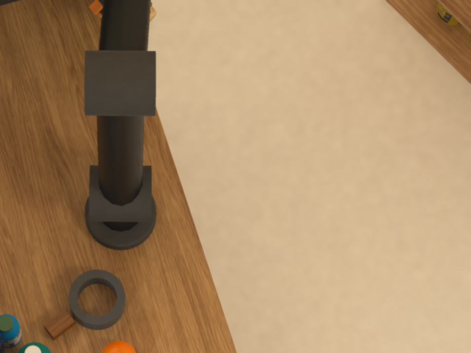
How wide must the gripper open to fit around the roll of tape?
Just about 0.11 m.
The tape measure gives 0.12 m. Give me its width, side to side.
From what you told me, 0.12 m.
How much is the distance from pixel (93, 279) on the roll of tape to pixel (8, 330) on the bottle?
0.23 m
